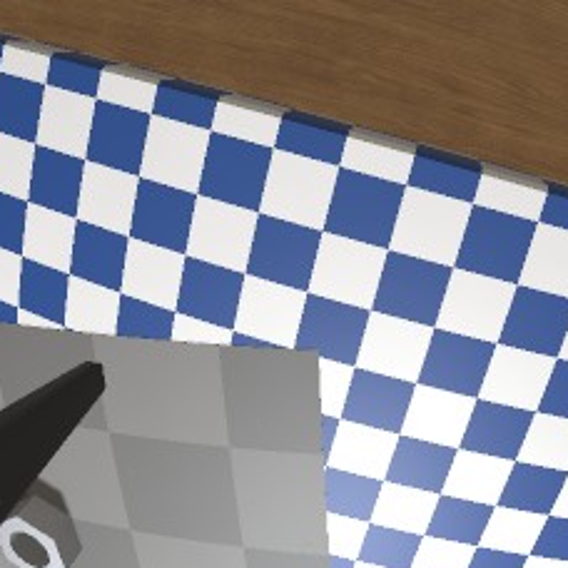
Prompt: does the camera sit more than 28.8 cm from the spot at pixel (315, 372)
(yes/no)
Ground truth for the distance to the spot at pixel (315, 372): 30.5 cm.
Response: Yes.

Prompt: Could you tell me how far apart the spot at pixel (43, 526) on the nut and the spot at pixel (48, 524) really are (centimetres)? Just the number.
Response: 0.4

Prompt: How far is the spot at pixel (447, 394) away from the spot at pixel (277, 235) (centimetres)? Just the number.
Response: 10.6

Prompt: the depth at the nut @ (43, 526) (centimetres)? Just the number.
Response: 35.7

